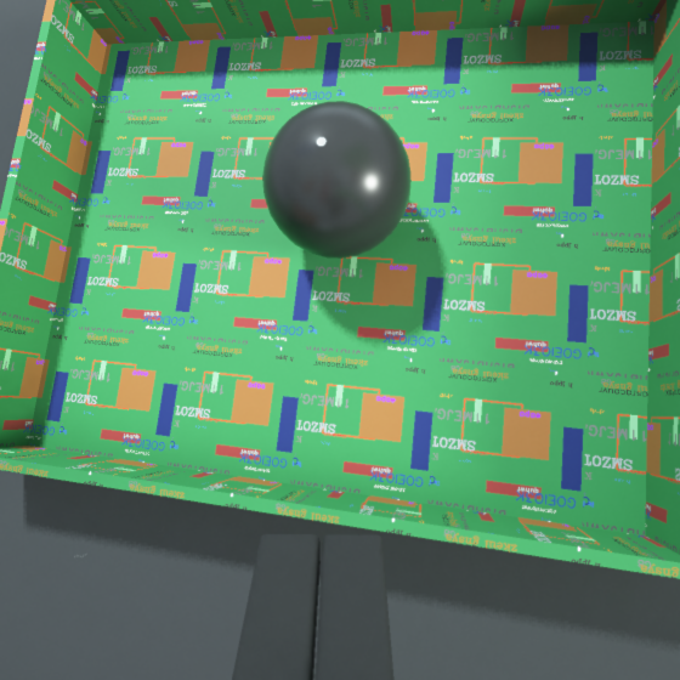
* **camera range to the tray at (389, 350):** 194 millimeters
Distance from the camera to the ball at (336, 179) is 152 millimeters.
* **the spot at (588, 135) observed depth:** 194 millimeters
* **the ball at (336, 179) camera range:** 152 millimeters
